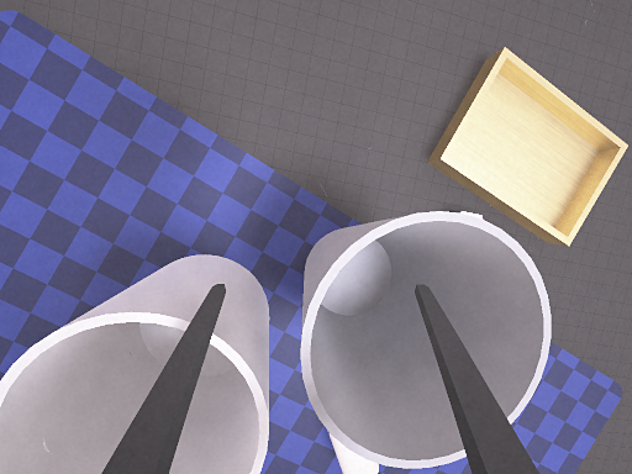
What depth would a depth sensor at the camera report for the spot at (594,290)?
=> Somewhere near 242 mm.
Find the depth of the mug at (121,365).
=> Looks like 161 mm.
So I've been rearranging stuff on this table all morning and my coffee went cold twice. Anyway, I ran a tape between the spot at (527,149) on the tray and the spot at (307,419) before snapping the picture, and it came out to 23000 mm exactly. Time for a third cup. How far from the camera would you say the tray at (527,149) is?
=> Approximately 218 mm.
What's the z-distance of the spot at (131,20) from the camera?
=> About 177 mm.
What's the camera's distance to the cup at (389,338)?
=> Looks like 175 mm.
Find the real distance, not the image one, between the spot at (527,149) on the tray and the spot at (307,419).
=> About 242 mm, going by the photo. Is 23000 mm a typo?
